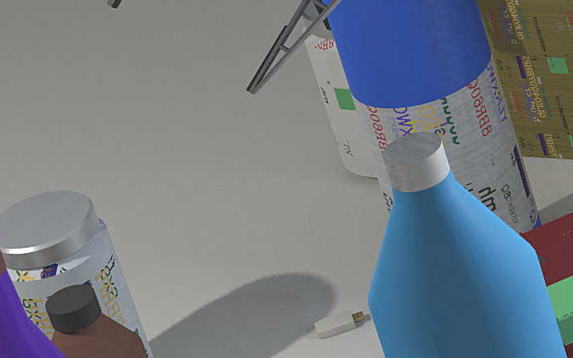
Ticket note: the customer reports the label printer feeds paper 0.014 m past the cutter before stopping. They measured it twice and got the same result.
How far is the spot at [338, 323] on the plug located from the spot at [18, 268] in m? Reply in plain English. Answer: Around 0.21 m, point to point.
